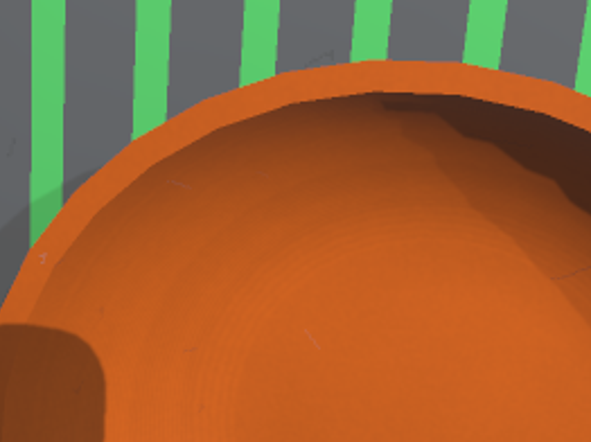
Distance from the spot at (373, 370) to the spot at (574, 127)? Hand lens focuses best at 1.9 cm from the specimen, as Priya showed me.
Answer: 4.5 cm.
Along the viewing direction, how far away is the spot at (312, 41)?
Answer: 12.9 cm.
